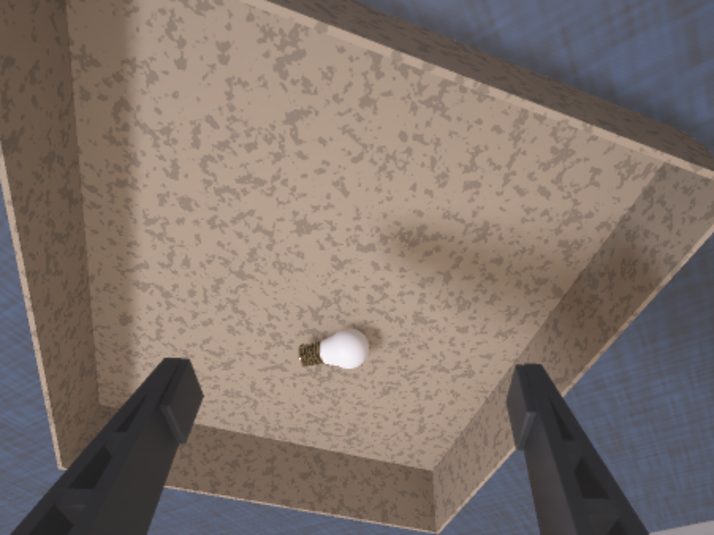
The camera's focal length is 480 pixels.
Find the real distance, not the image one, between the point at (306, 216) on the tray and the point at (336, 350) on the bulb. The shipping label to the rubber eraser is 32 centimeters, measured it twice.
They're about 6.7 centimeters apart.
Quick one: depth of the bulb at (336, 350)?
The bulb at (336, 350) sits about 23.2 centimeters away.
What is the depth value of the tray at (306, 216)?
20.9 centimeters or so.
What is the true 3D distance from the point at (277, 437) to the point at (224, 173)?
About 18.2 centimeters, straight-line.
